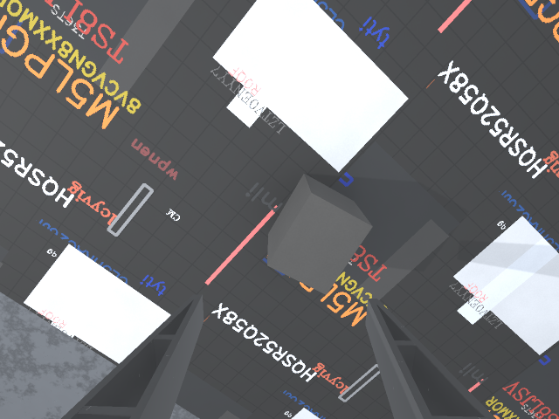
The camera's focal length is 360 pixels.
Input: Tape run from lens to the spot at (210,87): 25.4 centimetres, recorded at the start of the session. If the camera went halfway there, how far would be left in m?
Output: 0.127 m
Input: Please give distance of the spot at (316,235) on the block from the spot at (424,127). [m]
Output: 0.118 m
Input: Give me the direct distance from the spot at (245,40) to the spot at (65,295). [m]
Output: 0.25 m
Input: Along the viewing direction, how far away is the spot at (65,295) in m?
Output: 0.302 m
